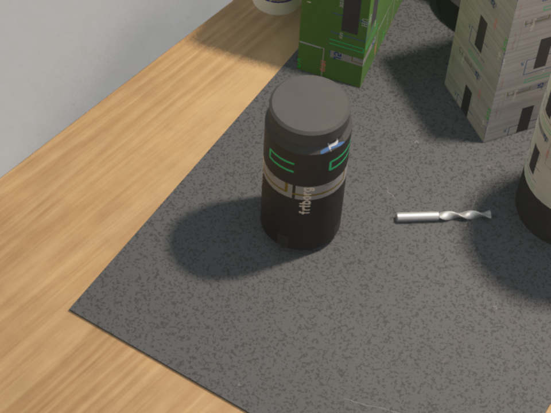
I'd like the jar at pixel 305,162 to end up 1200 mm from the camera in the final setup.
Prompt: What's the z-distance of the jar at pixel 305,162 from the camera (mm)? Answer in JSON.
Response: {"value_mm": 949}

